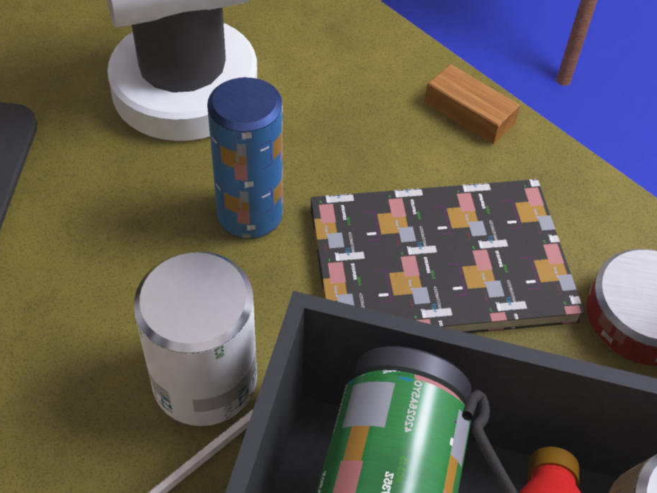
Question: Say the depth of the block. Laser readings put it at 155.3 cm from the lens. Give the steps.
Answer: Distance = 155.3 cm (your figure)
Answer: 155.3 cm
